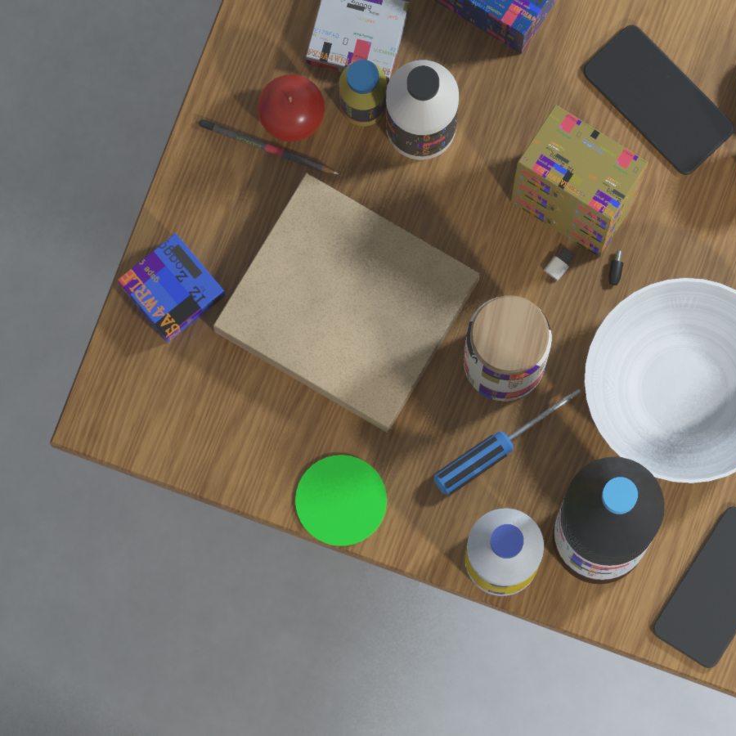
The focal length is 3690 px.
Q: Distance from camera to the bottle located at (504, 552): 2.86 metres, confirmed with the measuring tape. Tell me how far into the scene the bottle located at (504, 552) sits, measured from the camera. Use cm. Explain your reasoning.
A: Depth = 286.0 cm (given)
There's nothing to calculate: the depth is 286.0 cm.
